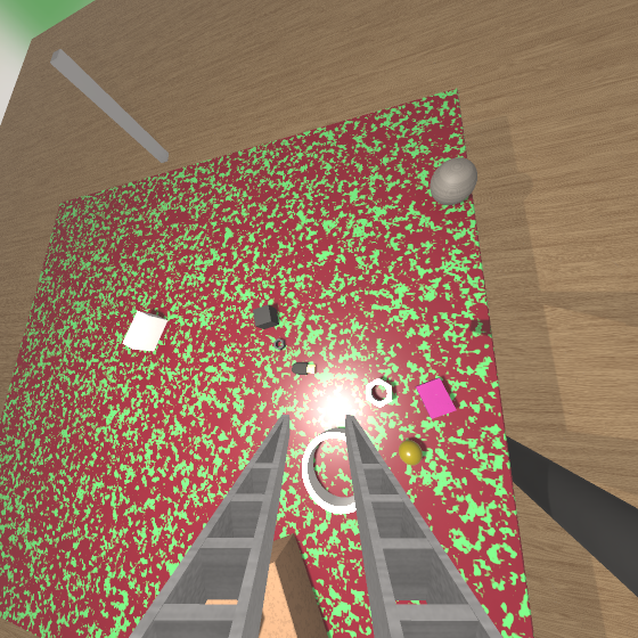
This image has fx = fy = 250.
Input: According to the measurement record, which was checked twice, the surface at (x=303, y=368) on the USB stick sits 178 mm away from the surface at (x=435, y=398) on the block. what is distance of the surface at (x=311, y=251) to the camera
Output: It's 413 mm away.
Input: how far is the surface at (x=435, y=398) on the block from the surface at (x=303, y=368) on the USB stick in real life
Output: It comes to 178 mm.
